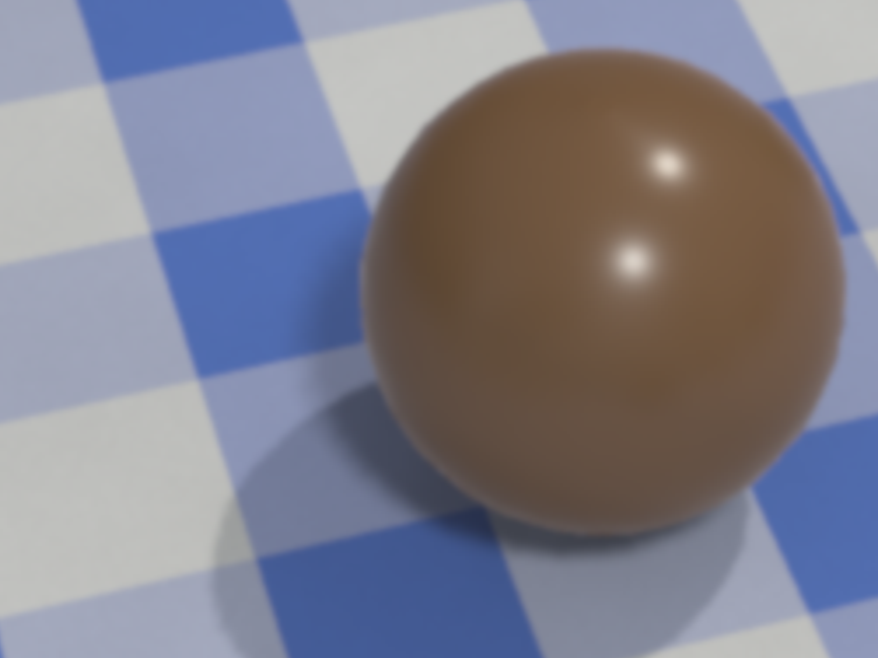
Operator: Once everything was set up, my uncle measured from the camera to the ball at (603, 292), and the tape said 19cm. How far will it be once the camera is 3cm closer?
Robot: 16cm
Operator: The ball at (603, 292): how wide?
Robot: 3cm
